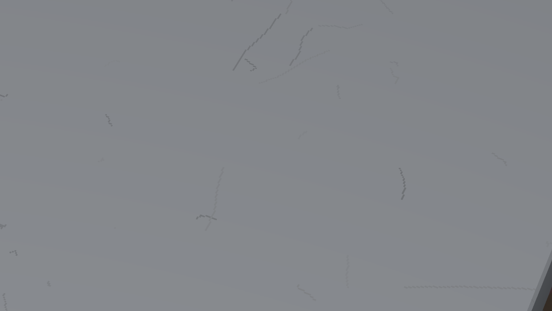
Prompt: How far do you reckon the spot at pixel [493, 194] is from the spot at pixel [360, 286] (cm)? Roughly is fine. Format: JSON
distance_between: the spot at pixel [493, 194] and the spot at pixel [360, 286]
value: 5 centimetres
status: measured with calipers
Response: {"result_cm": 5}

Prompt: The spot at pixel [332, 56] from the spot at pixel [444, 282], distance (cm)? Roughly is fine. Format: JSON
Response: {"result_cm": 9}

